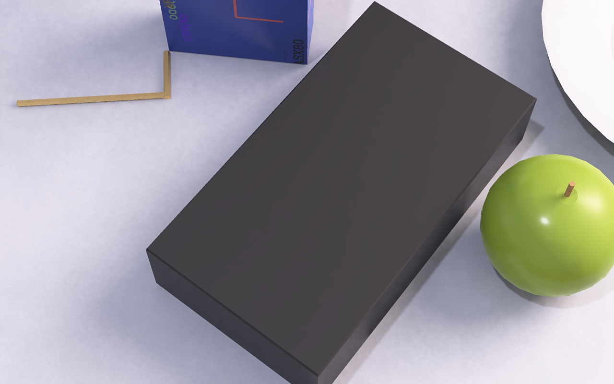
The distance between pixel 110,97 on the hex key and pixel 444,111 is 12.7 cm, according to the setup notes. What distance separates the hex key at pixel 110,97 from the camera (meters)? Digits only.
0.398
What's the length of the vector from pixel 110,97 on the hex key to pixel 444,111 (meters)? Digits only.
0.127
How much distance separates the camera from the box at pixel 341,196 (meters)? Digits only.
0.348
